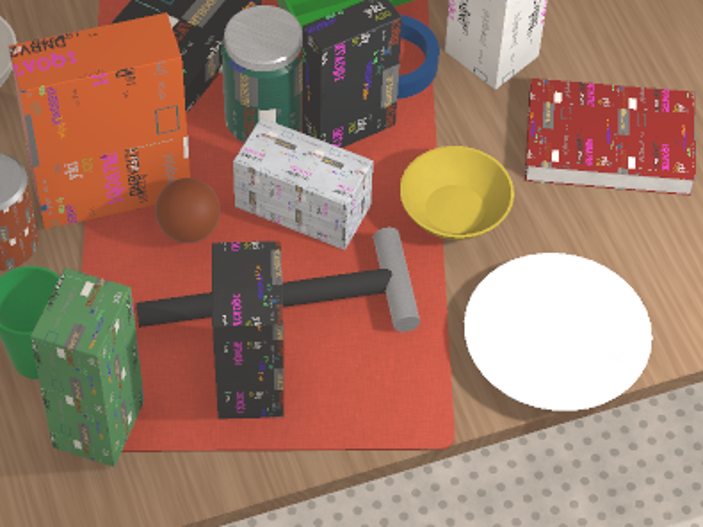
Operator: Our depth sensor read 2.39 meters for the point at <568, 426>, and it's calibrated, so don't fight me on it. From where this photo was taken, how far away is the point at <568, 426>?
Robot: 2.39 meters
